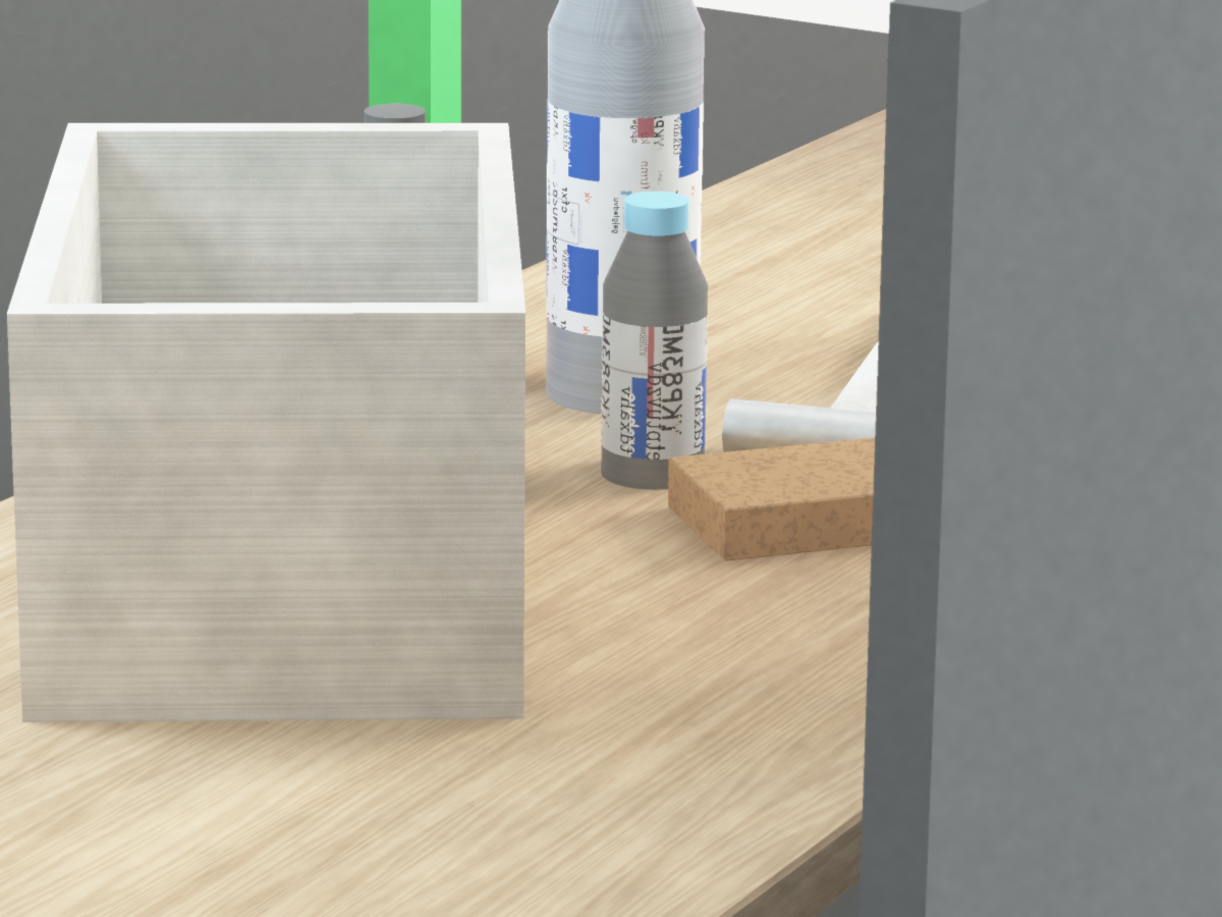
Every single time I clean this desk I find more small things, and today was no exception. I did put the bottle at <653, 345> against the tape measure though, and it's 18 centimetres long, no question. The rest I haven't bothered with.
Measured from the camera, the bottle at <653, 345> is 245 centimetres away.
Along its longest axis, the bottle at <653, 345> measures 18 centimetres.
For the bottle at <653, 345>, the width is 6 centimetres.
